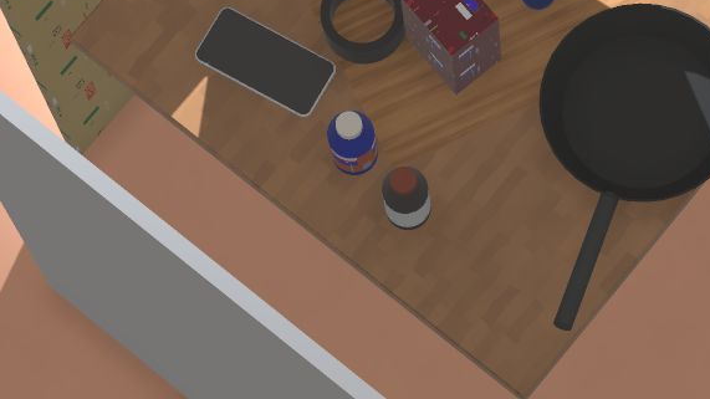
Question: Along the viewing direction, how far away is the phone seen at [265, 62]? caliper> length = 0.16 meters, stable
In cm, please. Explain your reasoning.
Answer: True size: about 16.0 cm (as stated)
Edges: (208, 31), (322, 93)
Size in pixels = sqrt((322 - 208)^2 + (93 - 31)^2) = 130 px
Focal length: about 3830 px
Distance = focal length * true size / size in pixels = 3830 * 16.0 / 130 = 471.4 cm
